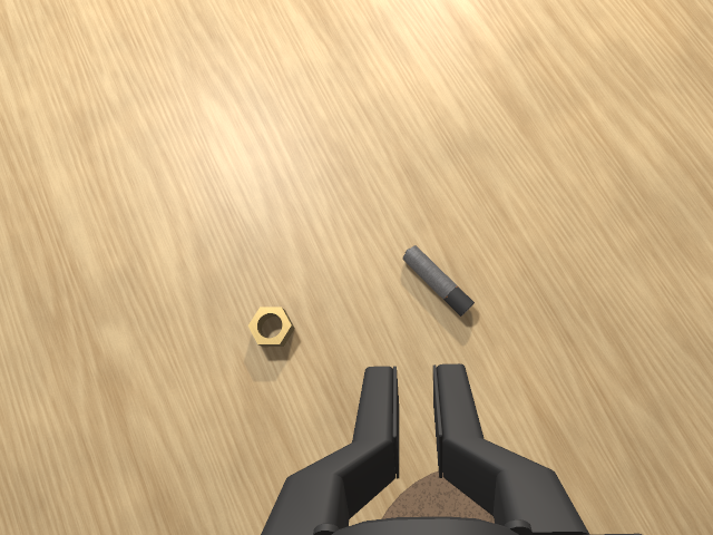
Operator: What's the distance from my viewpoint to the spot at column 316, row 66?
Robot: 31.5 centimetres
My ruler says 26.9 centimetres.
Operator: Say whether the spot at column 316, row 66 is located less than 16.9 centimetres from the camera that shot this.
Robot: nope
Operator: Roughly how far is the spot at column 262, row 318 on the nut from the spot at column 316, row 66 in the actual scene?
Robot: 13.6 centimetres
